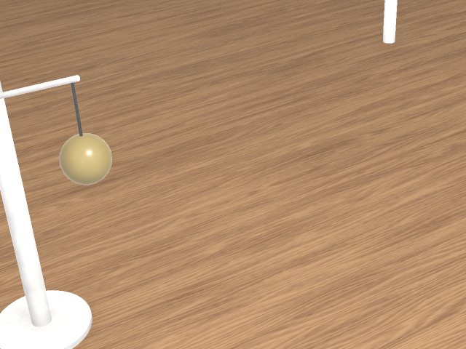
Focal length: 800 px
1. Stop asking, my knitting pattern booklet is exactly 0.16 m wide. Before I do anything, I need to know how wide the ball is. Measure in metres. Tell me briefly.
roughly 0.05 m
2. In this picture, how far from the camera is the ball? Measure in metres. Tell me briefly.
The depth is 0.84 m.
